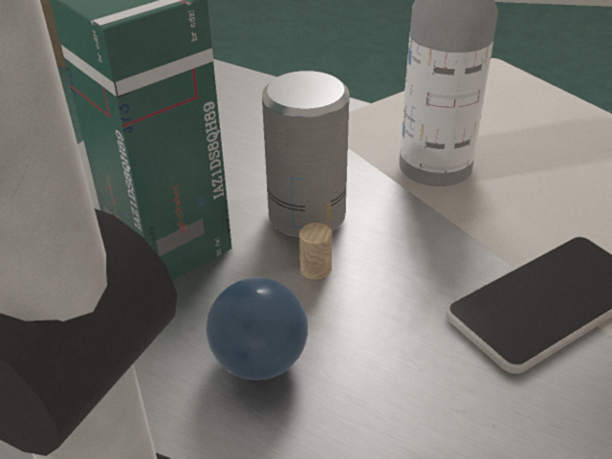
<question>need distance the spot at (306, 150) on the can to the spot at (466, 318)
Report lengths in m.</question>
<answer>0.169 meters</answer>
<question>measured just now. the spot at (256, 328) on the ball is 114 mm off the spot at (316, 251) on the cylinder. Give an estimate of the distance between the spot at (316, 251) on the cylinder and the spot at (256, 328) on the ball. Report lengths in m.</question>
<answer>0.114 meters</answer>
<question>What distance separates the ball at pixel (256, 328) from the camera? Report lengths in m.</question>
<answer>0.443 meters</answer>
